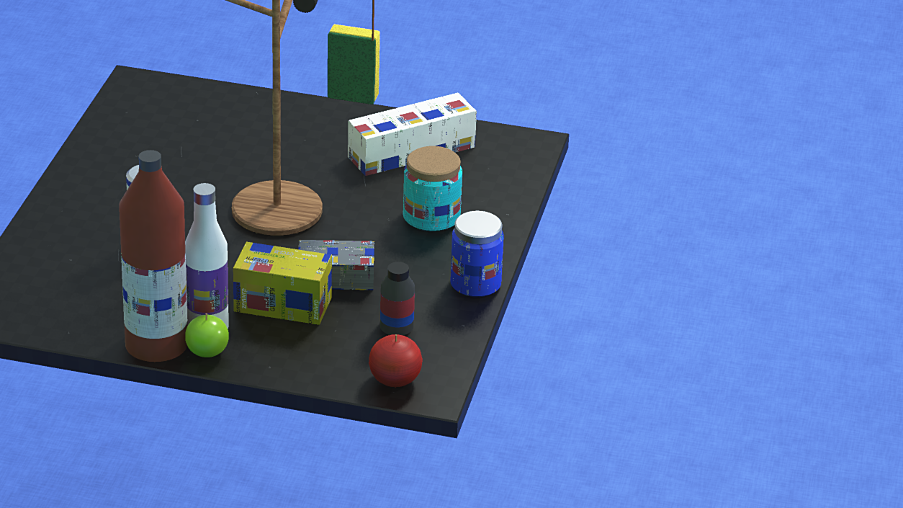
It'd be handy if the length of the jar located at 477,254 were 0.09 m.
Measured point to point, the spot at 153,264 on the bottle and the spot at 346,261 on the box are 0.34 m apart.
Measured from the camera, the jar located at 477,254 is 3.85 m away.
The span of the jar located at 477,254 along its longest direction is 0.12 m.
